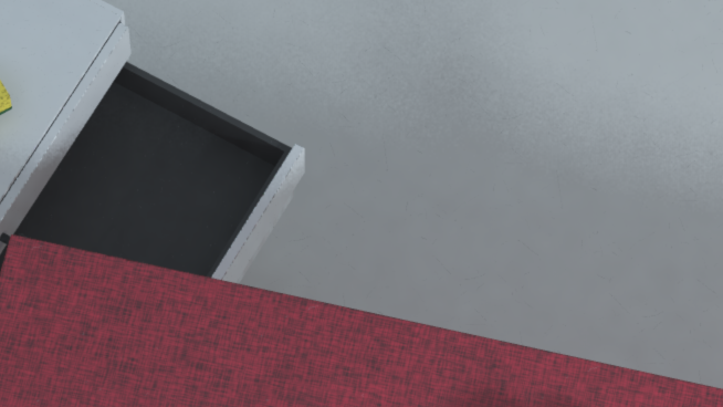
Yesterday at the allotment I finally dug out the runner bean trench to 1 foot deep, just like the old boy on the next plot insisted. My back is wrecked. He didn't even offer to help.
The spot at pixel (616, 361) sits 13.7 feet from the camera.
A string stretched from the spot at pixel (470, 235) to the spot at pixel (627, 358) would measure 0.8 feet.
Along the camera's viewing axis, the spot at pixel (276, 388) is 11.5 feet out.
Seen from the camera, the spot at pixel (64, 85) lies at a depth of 12.7 feet.
